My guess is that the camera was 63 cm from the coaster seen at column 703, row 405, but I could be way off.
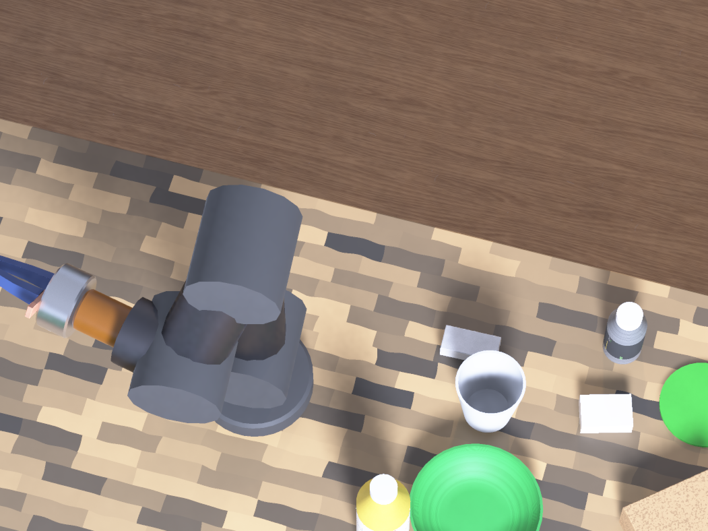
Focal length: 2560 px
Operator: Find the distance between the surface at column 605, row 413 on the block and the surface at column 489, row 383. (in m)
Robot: 0.14
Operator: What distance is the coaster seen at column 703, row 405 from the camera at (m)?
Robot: 2.96
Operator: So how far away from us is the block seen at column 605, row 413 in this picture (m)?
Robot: 2.93
